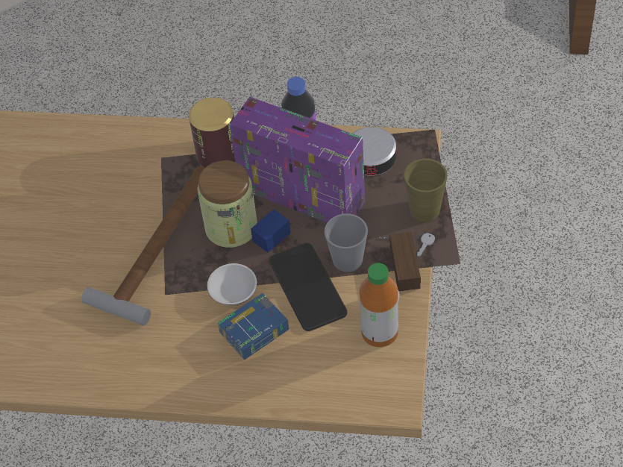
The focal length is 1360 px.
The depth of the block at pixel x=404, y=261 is 2.13 metres.
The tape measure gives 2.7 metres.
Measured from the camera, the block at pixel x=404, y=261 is 2.7 metres away.
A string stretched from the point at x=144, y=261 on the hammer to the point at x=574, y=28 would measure 2.16 metres.
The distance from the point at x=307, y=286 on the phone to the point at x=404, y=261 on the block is 0.2 metres.
